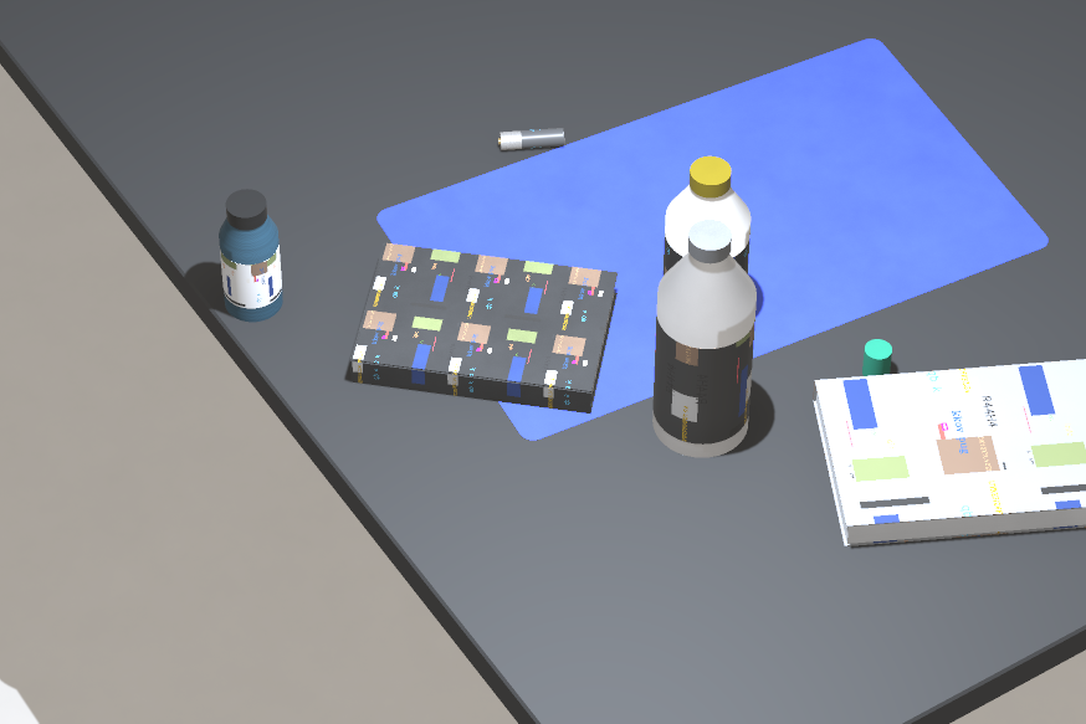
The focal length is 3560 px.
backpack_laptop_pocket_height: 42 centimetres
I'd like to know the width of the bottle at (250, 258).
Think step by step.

Depth ≈ 263.3 cm
Endpoints: (221, 257), (278, 253)
Apparent size = √((278 − 221)² + (257 − 253)²) = 57 px
Actual size = depth × apparent size ÷ focal length = 263.3 × 57 ÷ 3560 = 4.2 cm
